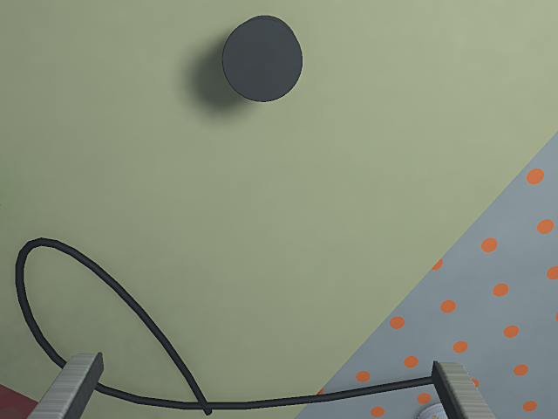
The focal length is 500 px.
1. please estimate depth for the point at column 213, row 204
Roughly 39.3 centimeters
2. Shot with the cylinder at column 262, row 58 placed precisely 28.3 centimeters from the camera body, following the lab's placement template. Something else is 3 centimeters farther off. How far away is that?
31.3 centimeters
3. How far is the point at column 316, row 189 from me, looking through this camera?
Roughly 38.9 centimeters
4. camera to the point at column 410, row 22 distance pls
Roughly 34.3 centimeters
